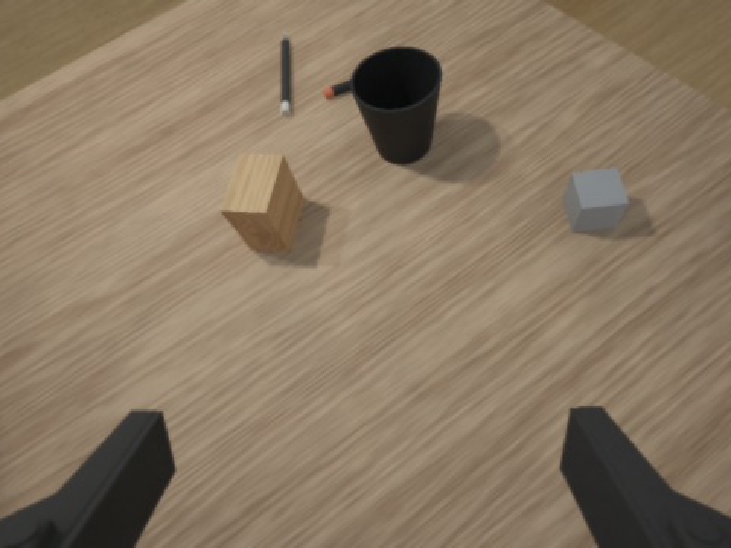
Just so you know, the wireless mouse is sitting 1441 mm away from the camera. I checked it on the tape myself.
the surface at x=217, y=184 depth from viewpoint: 492 mm
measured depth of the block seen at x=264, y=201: 386 mm
